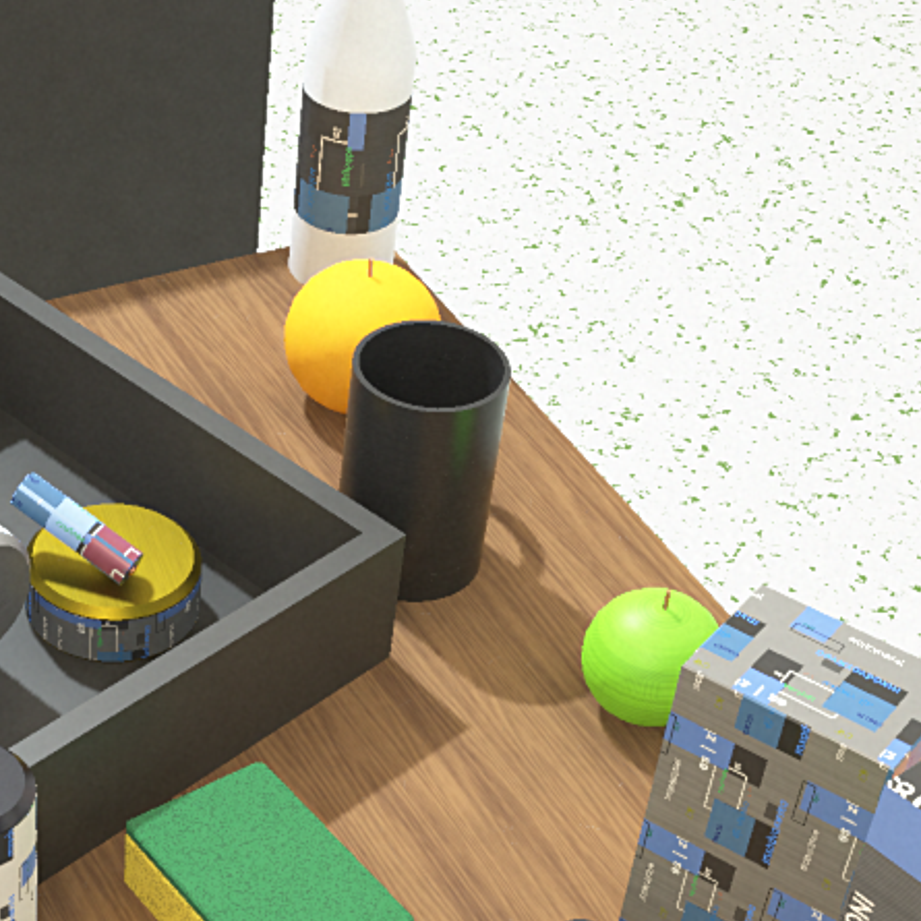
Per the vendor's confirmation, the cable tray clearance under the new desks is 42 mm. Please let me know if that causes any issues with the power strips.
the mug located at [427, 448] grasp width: 72 mm
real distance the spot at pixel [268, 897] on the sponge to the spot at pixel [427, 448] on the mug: 251 mm
